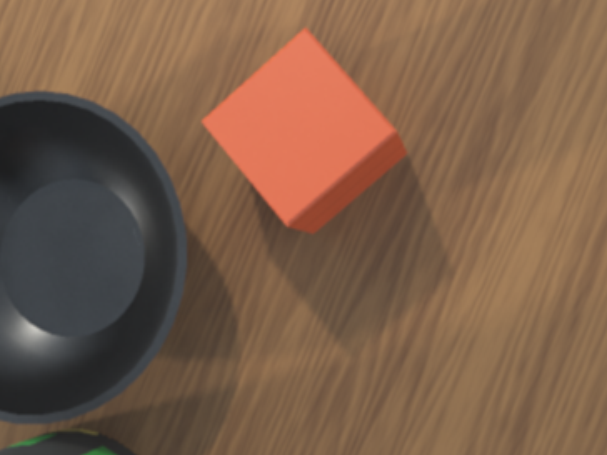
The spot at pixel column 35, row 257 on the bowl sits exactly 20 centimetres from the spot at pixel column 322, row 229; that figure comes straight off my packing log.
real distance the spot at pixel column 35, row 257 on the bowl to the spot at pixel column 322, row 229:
20 centimetres
